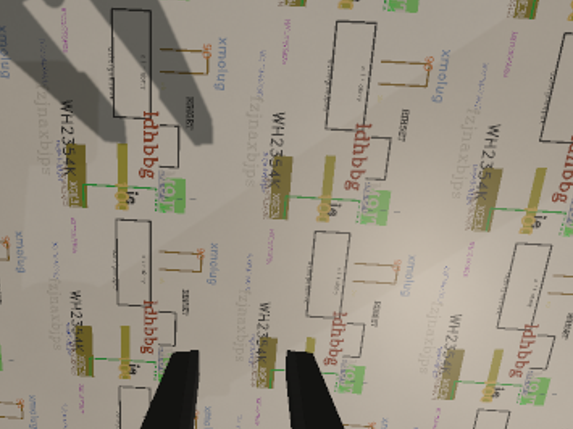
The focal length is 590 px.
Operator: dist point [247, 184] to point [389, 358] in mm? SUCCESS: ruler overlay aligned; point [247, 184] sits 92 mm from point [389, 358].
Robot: 92
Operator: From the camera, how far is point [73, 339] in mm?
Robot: 232
